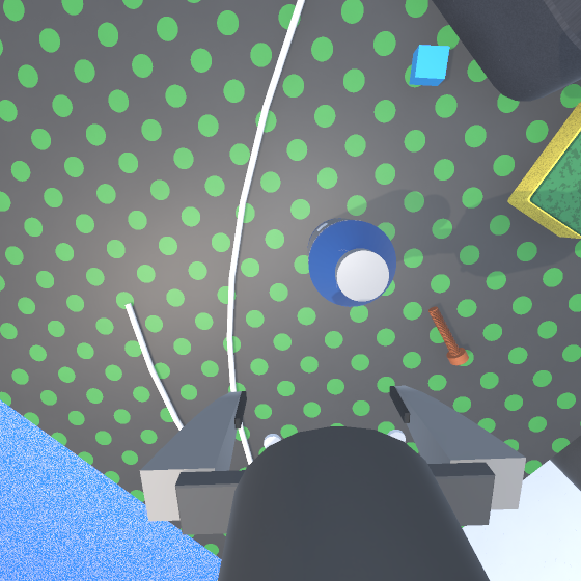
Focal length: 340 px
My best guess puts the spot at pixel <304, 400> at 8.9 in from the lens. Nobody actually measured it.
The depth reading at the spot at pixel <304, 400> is 15.1 in.
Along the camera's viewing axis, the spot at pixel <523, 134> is 12.4 in out.
